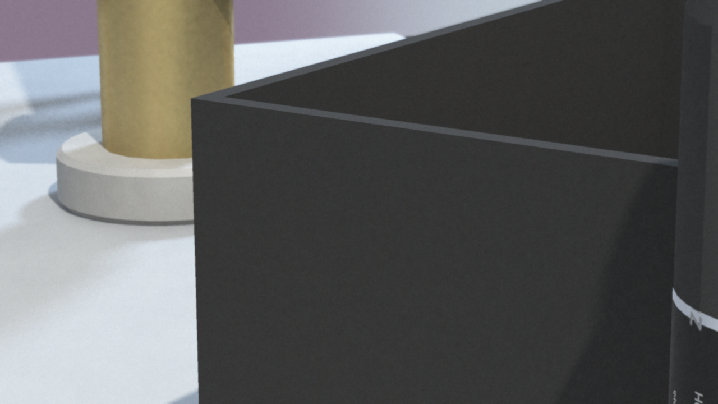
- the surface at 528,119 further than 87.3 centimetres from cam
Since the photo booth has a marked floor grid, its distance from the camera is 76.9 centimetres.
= no
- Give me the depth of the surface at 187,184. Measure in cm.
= 97.9
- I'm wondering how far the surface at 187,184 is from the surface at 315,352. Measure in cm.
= 39.7
